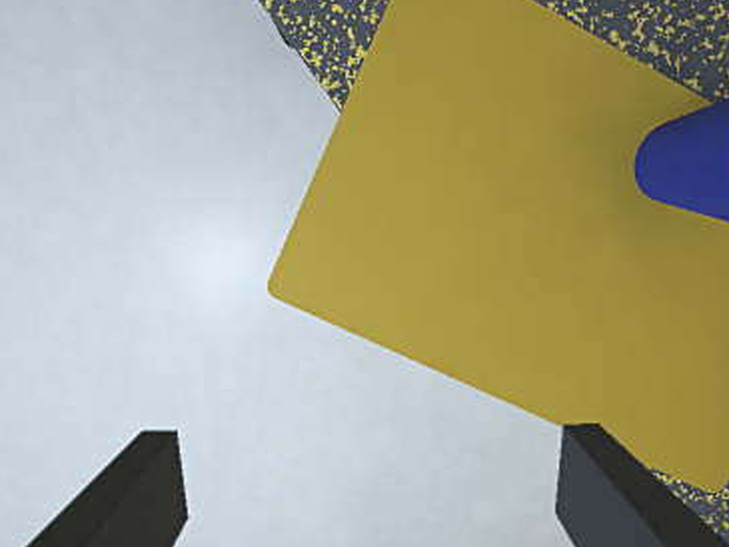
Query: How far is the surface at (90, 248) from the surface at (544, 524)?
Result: My estimate is 157.7 centimeters.
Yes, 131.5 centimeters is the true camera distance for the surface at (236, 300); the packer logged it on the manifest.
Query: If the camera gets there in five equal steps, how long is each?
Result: That comes to 26.3 centimeters.
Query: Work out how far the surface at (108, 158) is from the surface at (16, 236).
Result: 33.4 centimeters
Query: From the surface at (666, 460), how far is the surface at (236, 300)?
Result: 110.6 centimeters
